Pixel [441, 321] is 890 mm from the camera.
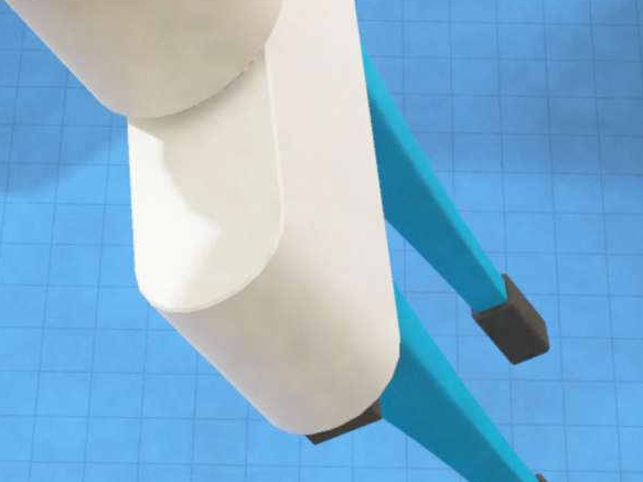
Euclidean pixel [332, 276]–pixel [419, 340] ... 58 mm.
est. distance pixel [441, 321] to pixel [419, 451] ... 52 mm.
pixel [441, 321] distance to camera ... 890 mm.
